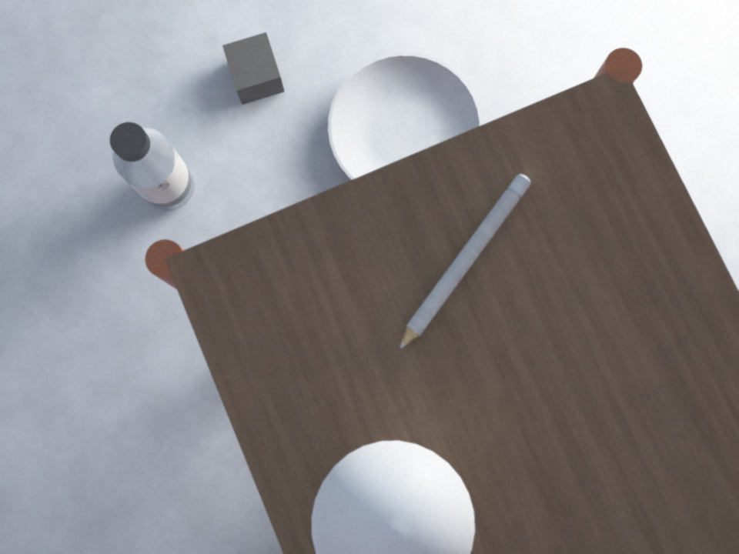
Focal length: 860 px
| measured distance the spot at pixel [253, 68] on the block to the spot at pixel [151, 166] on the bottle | 16 cm. |
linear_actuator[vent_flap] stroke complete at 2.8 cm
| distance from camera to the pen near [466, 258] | 40 cm. |
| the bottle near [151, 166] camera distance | 73 cm. |
